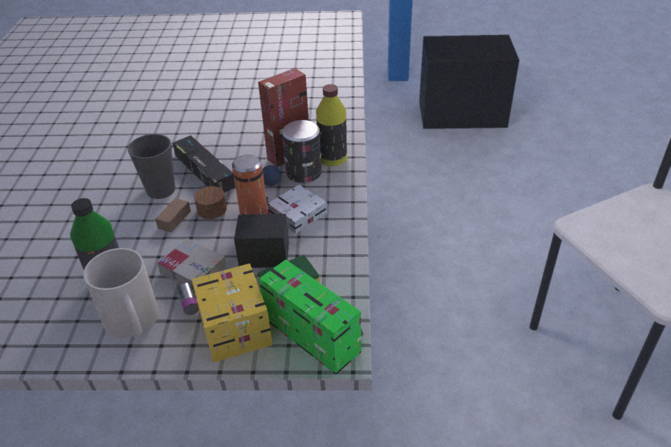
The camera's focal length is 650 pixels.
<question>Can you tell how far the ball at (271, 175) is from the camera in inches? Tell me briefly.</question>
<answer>Looks like 50.9 in.</answer>
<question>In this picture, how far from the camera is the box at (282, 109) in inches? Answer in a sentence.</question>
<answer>I'd estimate 51 in.</answer>
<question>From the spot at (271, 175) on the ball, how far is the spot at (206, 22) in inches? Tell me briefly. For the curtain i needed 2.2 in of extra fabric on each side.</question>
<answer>~33.4 in</answer>
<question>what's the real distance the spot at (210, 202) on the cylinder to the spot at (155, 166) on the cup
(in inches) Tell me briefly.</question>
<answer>Somewhere around 5.1 in.</answer>
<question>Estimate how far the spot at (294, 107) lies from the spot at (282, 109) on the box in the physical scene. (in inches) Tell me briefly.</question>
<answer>1.2 in or so.</answer>
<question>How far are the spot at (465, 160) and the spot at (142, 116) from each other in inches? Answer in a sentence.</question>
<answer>I'd say 67.6 in.</answer>
